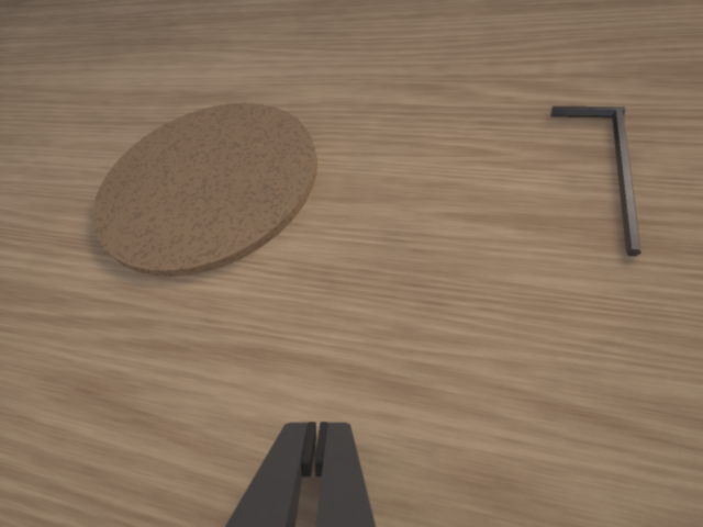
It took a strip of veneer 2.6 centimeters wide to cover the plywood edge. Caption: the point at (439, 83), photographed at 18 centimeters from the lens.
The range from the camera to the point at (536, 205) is 13.7 centimeters.
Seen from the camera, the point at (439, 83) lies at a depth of 18 centimeters.
